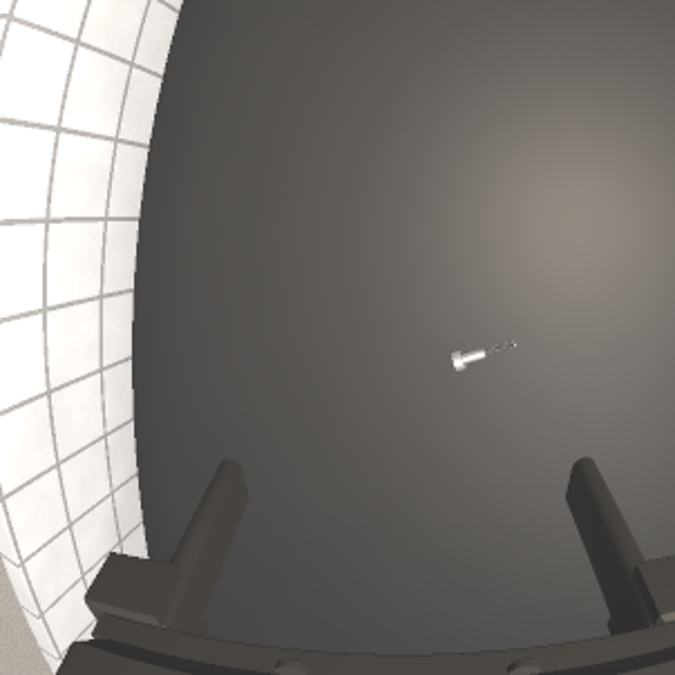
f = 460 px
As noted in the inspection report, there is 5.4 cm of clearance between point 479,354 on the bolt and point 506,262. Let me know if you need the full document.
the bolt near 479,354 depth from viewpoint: 25.1 cm.
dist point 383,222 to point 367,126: 5.8 cm.
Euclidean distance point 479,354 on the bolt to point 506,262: 5.4 cm.
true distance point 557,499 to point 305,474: 17.1 cm.
